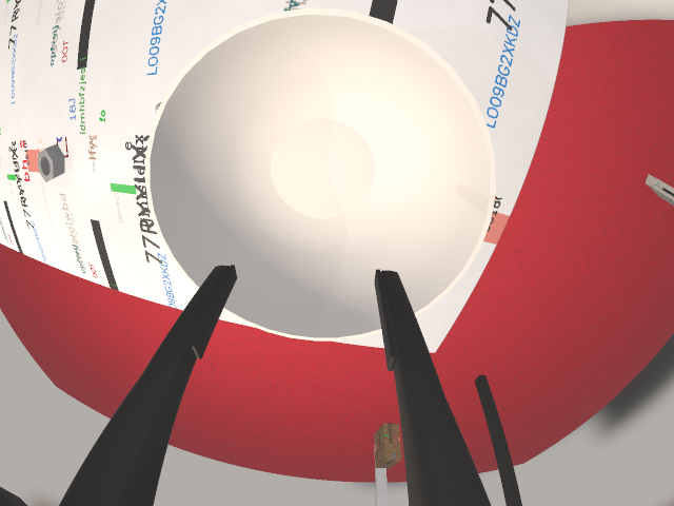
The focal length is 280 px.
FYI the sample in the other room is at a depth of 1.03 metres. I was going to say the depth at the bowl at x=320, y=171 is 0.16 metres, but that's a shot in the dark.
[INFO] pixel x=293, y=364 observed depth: 1.53 metres
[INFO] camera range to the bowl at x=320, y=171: 0.18 metres
